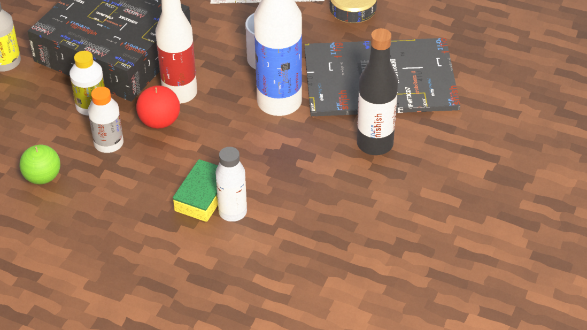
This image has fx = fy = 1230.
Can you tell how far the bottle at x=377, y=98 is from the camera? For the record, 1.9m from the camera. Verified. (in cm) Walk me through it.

Distance from the camera = 190.0 cm (from the question)
There's nothing to calculate: the depth is 190.0 cm.
